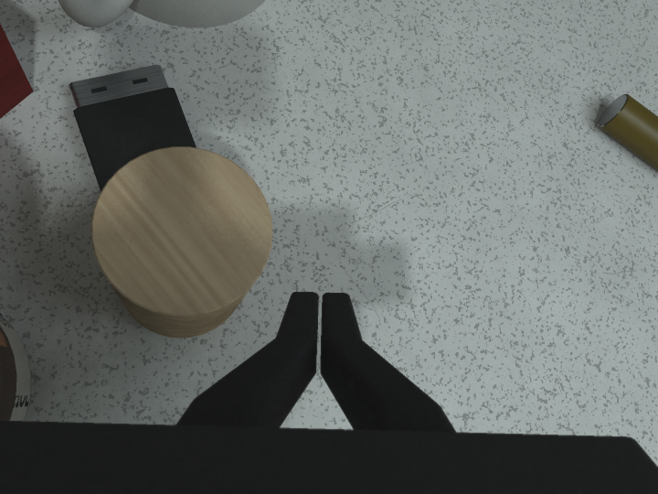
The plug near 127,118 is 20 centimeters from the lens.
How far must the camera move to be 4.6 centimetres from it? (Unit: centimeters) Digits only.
15.4
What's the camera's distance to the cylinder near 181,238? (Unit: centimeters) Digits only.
14
